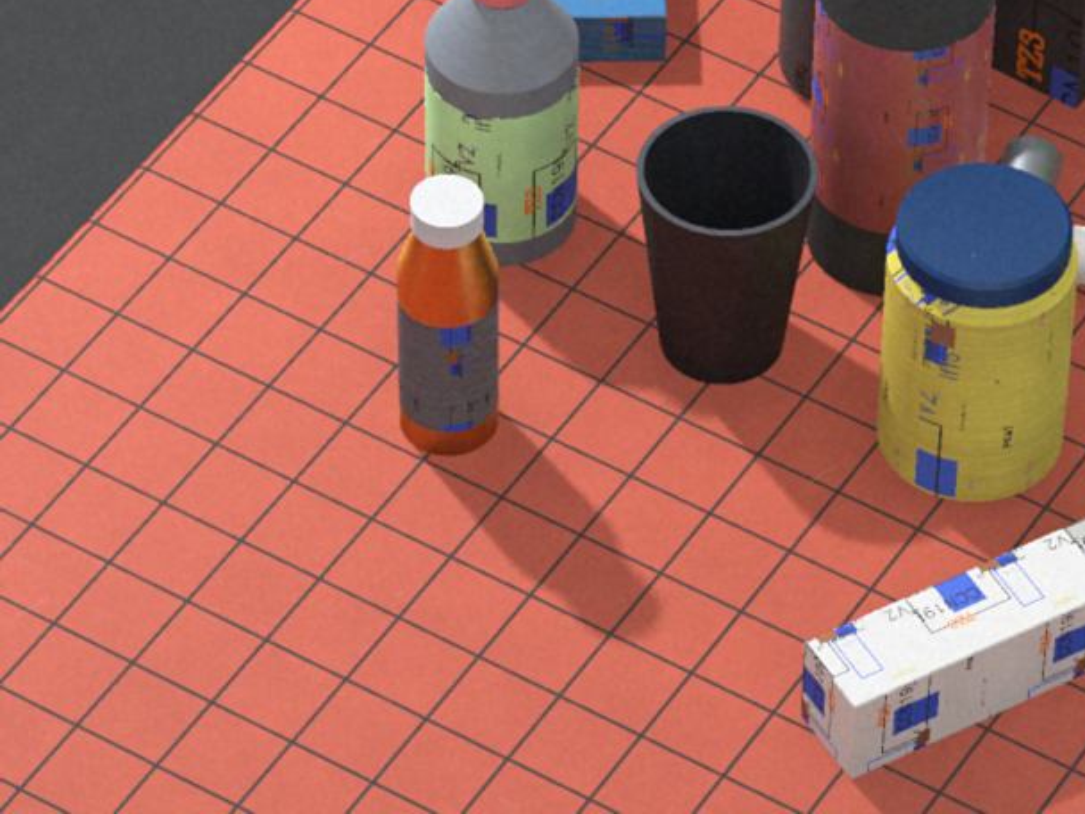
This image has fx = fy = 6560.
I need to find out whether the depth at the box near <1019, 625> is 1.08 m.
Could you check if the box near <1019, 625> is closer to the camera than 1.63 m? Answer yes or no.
No
